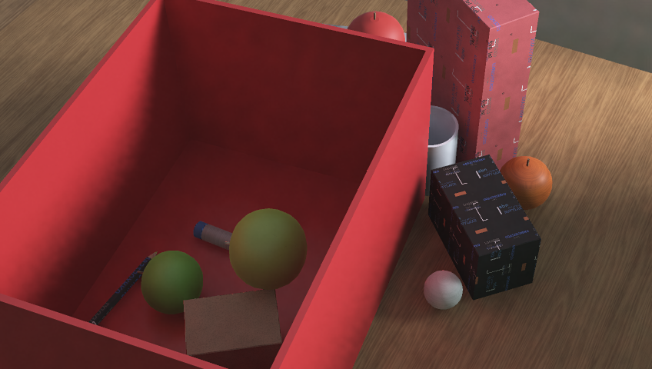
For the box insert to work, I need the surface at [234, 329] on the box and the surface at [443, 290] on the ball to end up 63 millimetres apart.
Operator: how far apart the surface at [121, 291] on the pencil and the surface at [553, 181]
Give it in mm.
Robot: 499 millimetres.
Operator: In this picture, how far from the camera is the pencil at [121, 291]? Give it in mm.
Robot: 1014 millimetres.
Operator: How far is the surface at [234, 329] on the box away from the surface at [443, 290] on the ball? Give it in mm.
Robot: 220 millimetres.
